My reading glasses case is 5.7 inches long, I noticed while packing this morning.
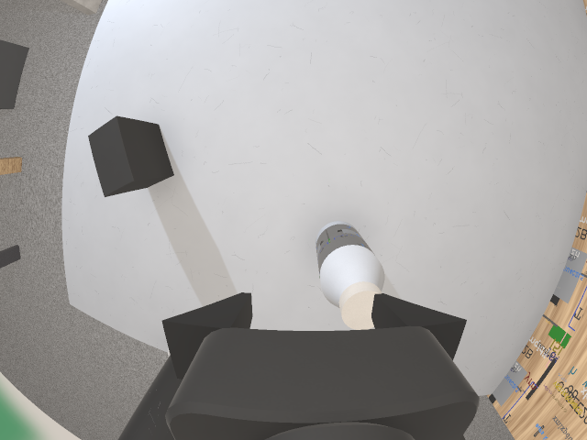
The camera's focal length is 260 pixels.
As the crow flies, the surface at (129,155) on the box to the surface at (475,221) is 16 inches.
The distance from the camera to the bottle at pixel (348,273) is 7 inches.
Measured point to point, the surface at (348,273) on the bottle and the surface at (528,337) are 19 inches apart.
